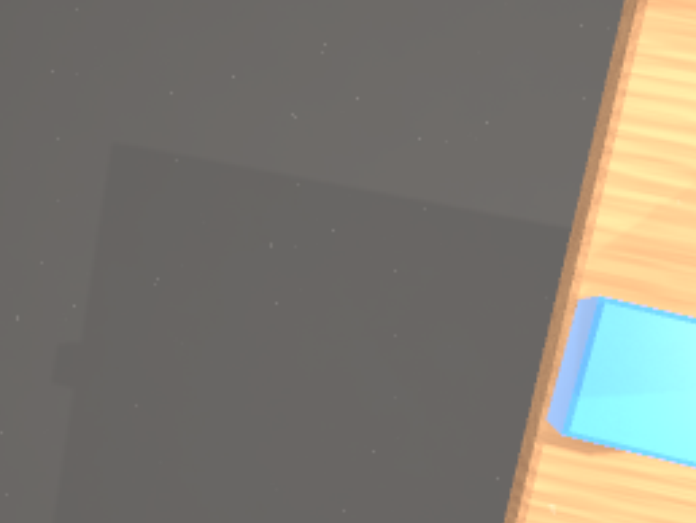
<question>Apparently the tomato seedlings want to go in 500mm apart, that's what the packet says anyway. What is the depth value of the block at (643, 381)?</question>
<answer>Approximately 161mm.</answer>
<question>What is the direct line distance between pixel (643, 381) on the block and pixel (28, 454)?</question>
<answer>Around 1037mm.</answer>
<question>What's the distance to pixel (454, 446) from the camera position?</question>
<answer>I'd estimate 970mm.</answer>
